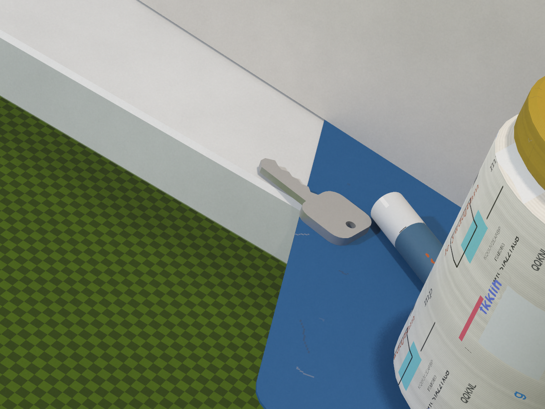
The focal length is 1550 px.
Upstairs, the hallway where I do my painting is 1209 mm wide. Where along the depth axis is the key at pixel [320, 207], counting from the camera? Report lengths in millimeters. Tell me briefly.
Roughly 579 mm.
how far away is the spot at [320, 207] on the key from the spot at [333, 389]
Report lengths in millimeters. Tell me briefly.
Approximately 92 mm.
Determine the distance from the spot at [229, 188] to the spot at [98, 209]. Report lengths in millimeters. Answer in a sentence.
My estimate is 1075 mm.
